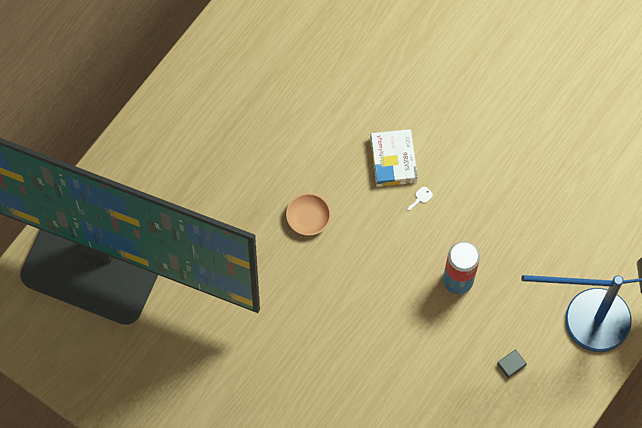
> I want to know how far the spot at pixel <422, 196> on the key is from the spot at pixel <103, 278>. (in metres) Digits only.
0.57
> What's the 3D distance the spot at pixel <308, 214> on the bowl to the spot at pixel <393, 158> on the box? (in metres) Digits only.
0.18
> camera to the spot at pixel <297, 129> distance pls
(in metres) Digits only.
3.44
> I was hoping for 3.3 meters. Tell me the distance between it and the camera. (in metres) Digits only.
3.44
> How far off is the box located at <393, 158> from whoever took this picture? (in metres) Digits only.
3.4
